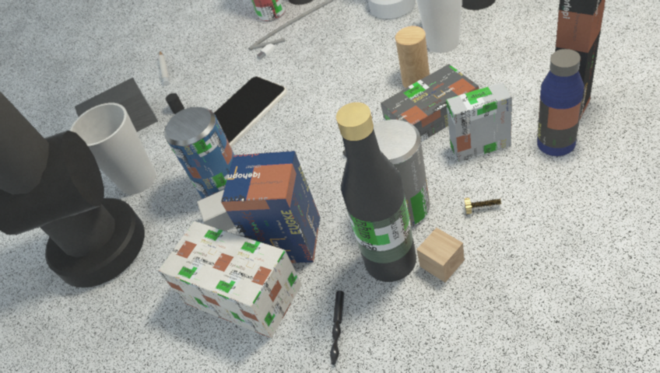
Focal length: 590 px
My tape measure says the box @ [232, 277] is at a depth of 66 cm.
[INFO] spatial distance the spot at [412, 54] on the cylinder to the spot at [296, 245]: 33 cm.
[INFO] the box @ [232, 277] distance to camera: 66 cm.
